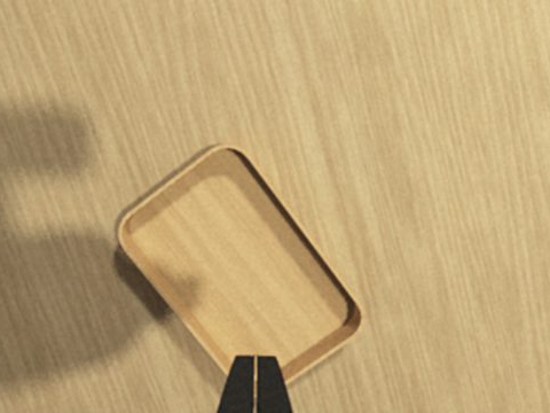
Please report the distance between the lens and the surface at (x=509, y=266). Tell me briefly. Roughly 29.8 centimeters.
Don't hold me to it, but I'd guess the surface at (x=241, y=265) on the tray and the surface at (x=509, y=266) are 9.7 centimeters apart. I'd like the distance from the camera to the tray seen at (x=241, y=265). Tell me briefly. 28.2 centimeters or so.
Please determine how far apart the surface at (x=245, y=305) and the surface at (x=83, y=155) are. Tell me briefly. 14.4 centimeters
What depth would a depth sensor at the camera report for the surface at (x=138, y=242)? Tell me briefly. Somewhere near 27.5 centimeters.
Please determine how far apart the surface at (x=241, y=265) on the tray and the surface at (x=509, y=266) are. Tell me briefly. Estimated: 17.8 centimeters.
